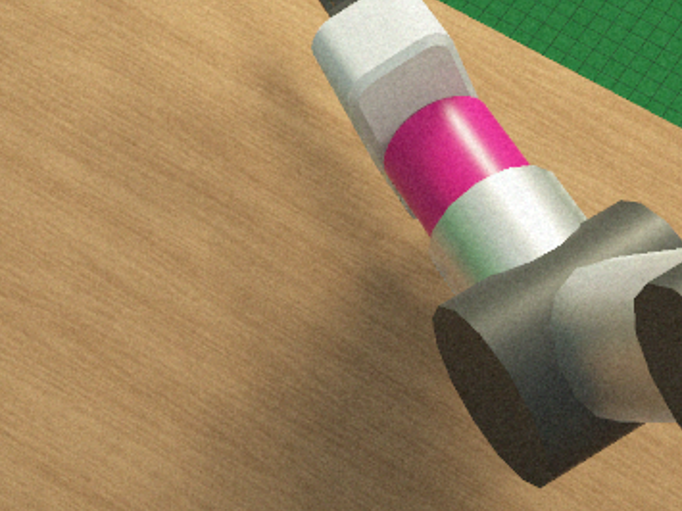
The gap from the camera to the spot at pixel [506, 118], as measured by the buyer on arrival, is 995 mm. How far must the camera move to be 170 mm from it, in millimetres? 825 mm
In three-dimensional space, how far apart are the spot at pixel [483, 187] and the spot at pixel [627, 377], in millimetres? ~129 mm
